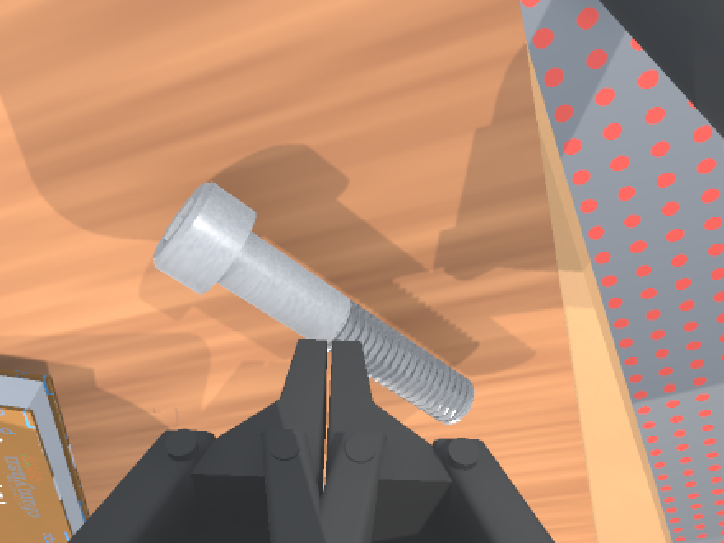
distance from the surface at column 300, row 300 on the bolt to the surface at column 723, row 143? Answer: About 0.829 m.
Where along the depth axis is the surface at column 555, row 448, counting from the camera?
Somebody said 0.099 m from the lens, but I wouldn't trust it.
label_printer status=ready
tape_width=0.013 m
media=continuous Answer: About 0.16 m.
